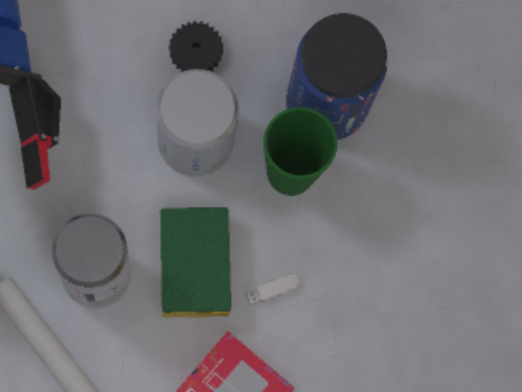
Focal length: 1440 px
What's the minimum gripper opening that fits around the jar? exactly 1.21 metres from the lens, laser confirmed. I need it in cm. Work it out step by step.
Depth ≈ 121.0 cm, as given
Edges: (297, 51), (376, 91)
Apparent span = √((376 - 297)² + (91 - 51)²) = 89 px
Actual span = depth × apparent span / focal length = 121.0 × 89 / 1440 = 7.5 cm
